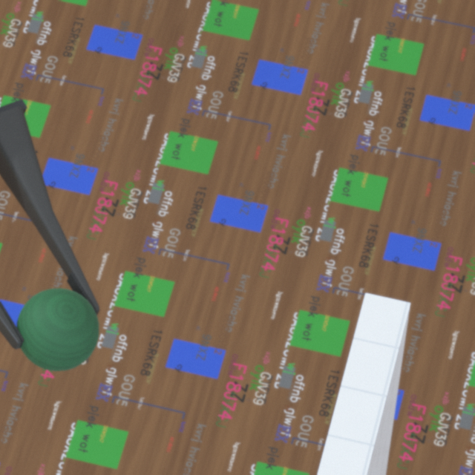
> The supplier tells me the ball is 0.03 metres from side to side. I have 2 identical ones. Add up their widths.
0.06 metres
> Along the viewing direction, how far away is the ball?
1.17 metres
